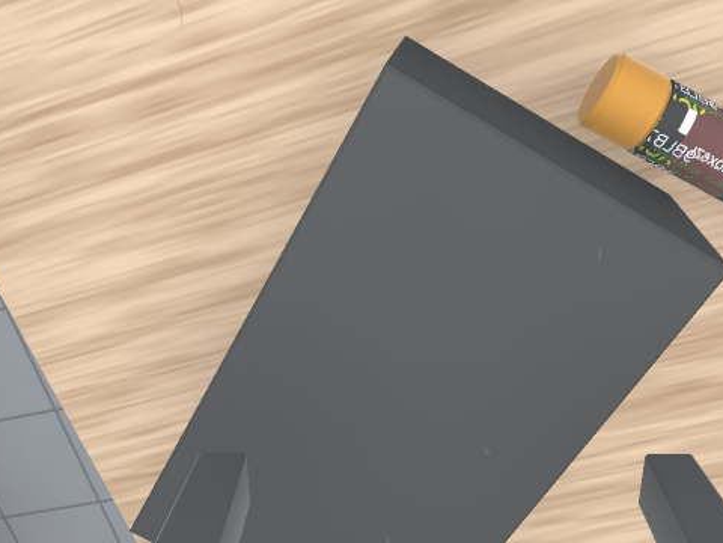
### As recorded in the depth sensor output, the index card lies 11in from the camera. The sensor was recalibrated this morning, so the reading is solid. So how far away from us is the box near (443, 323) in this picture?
The z-distance from the camera to the box near (443, 323) is 6in.

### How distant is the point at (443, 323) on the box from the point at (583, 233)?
In the real scene, the point at (443, 323) on the box and the point at (583, 233) are separated by 1.3in, point to point.

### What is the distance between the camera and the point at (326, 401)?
The distance between the lens and the point at (326, 401) is 6.4in.

